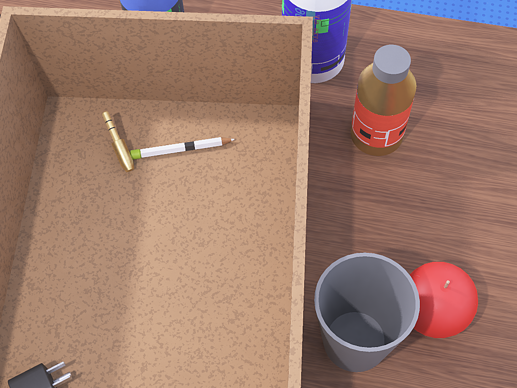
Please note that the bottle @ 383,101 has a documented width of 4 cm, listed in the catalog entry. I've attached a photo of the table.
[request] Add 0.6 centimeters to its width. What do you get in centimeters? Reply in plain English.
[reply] That would be 4.6 centimeters.
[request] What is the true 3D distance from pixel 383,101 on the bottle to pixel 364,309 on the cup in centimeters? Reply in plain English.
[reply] I get 14.6 centimeters.
